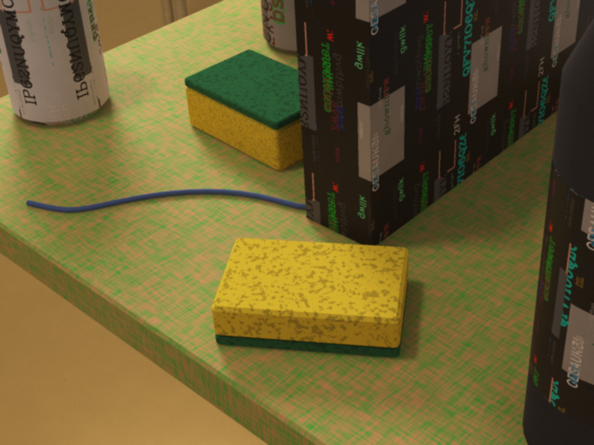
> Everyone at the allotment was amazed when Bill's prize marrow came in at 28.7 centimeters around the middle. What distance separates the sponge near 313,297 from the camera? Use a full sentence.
The range from the camera to the sponge near 313,297 is 52.7 centimeters.
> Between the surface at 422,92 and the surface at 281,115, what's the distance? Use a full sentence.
The direct distance between the surface at 422,92 and the surface at 281,115 works out to 11.7 centimeters.
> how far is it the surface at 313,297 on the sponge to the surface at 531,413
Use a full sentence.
A straight line from the surface at 313,297 on the sponge to the surface at 531,413 would be 12.9 centimeters long.
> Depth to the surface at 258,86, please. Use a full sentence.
The distance between the lens and the surface at 258,86 is 69.7 centimeters.
